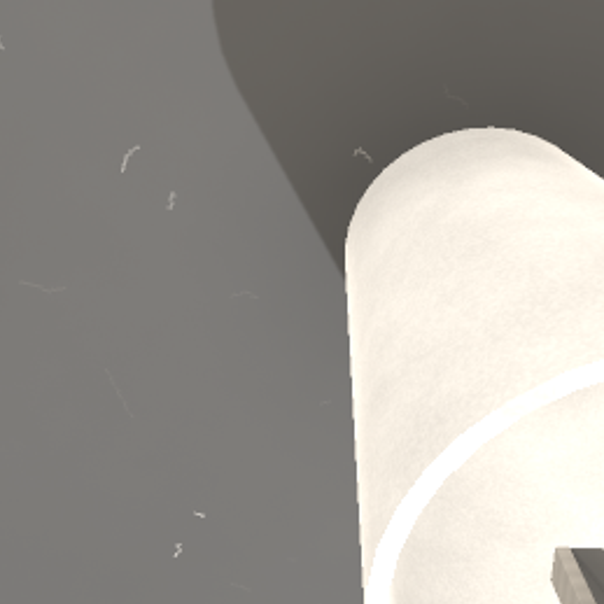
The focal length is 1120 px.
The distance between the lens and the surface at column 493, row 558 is 0.21 meters.
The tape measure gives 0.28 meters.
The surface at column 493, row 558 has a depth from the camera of 0.28 meters.
